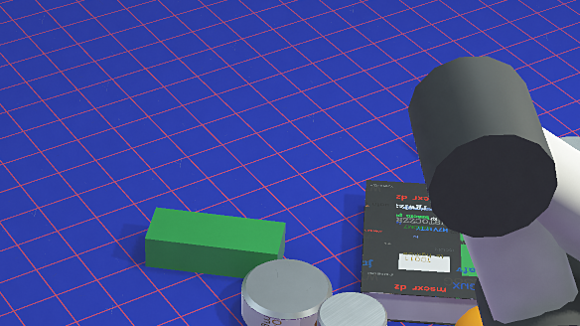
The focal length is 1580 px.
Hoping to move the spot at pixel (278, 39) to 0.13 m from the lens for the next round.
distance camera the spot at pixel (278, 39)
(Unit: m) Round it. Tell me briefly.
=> It's about 1.89 m away.
